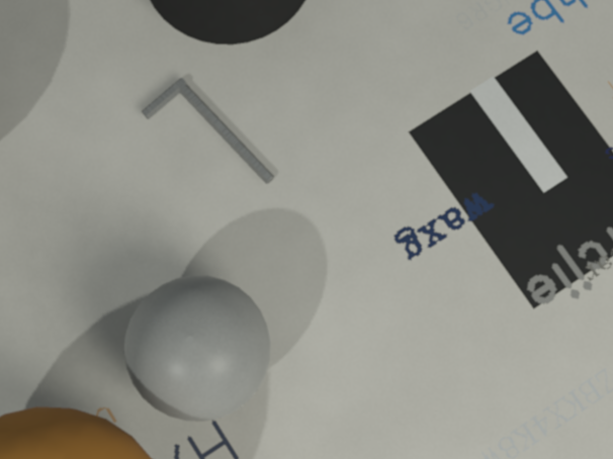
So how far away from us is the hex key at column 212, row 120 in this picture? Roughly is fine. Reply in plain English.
The hex key at column 212, row 120 sits 31cm from the camera.

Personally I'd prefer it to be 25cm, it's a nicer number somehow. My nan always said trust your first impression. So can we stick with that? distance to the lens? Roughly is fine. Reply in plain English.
The distance between the lens and the hex key at column 212, row 120 is 31cm.

